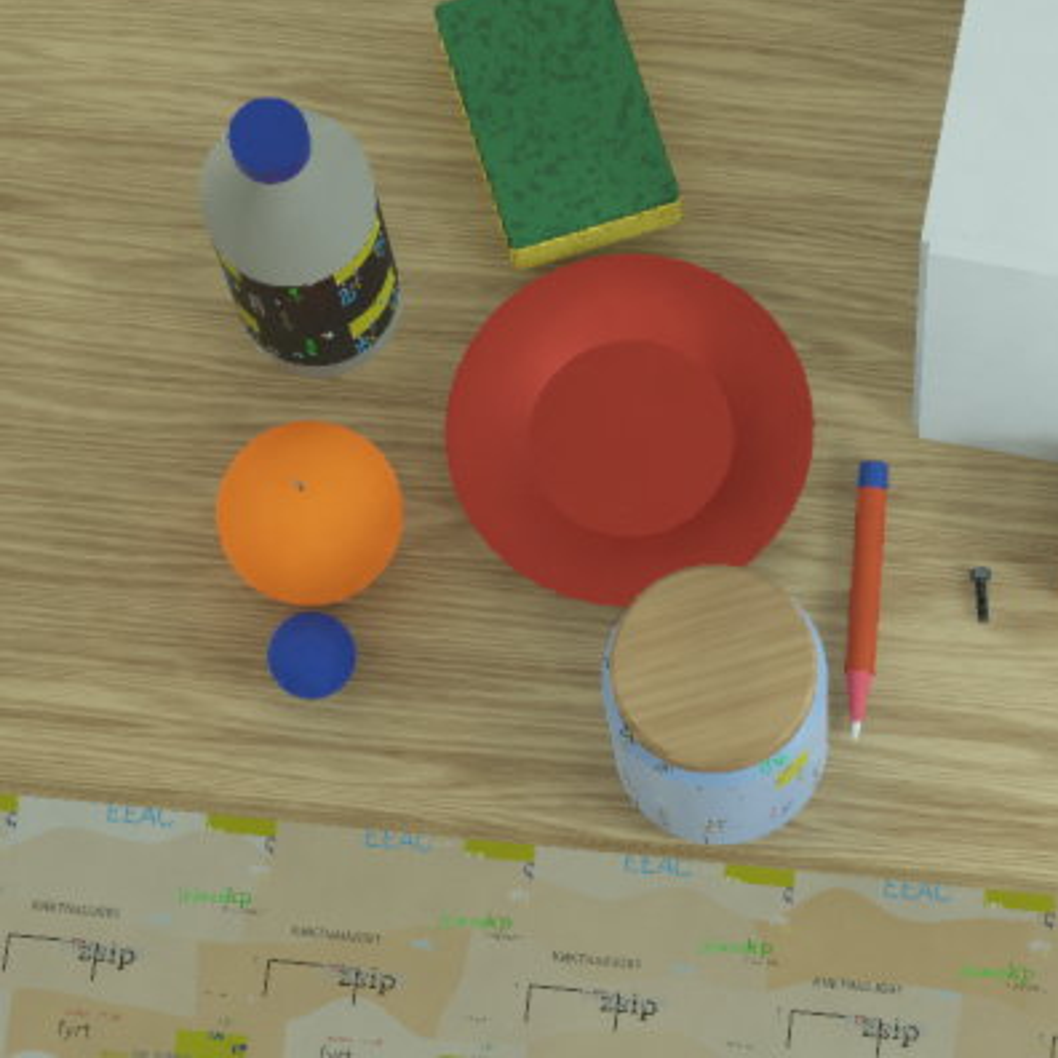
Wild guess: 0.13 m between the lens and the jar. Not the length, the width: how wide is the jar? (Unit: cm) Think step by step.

Depth ≈ 181.0 cm
Edges: (605, 703), (826, 703)
Size in the image = 826 - 605 = 221 px
Focal length ≈ 4820 px
Actual size = depth * size in the image / focal length = 181.0 * 221 / 4820 = 8.3 cm
